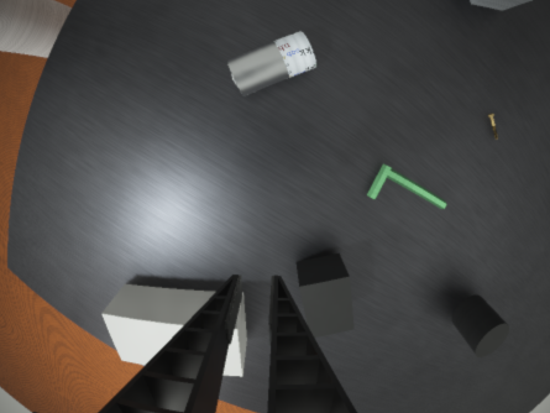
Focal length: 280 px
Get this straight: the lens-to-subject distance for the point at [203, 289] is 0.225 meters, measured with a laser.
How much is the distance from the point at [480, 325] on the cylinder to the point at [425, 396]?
Approximately 0.18 meters
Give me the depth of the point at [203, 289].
0.225 meters
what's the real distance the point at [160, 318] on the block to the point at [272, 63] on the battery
Approximately 0.192 meters
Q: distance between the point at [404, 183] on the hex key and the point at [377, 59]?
Approximately 0.092 meters
